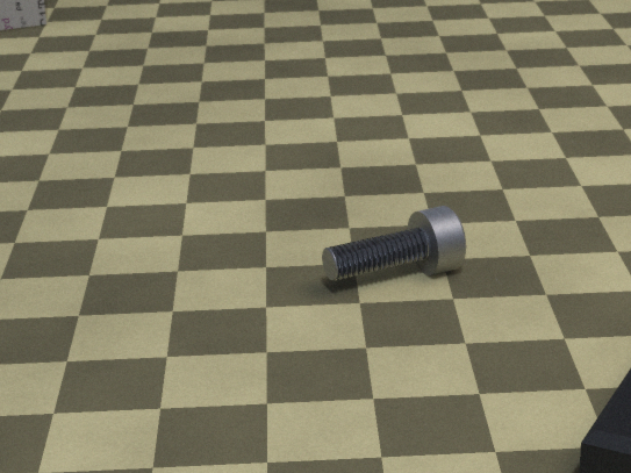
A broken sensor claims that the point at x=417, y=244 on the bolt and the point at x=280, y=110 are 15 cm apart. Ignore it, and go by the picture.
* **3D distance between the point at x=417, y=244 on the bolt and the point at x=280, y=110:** 12.9 cm
